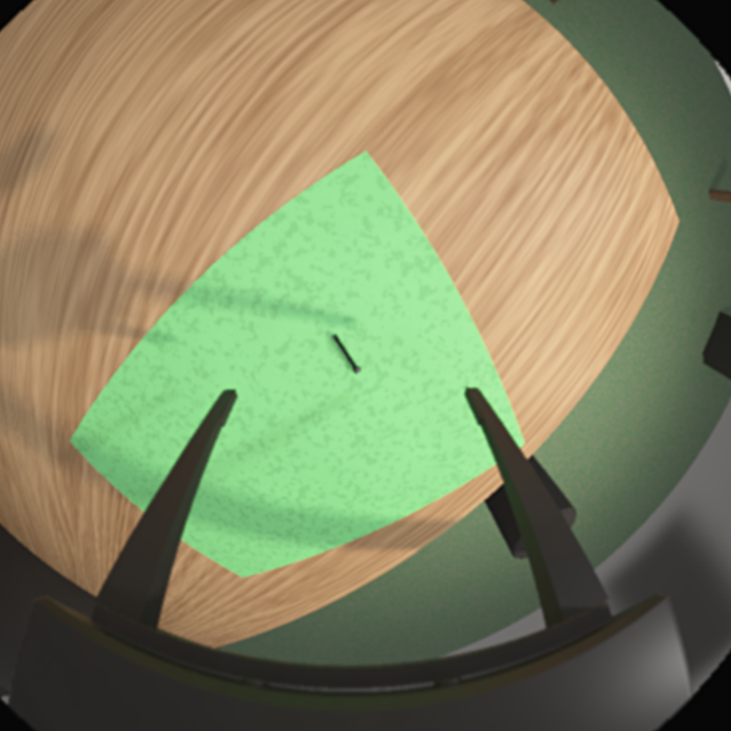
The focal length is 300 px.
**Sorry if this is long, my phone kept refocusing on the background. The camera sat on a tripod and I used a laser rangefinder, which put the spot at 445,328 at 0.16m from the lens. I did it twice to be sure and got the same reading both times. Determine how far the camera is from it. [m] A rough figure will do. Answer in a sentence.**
It's 0.16m away.

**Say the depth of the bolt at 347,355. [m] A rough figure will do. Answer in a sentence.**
The camera is 0.16m from the bolt at 347,355.

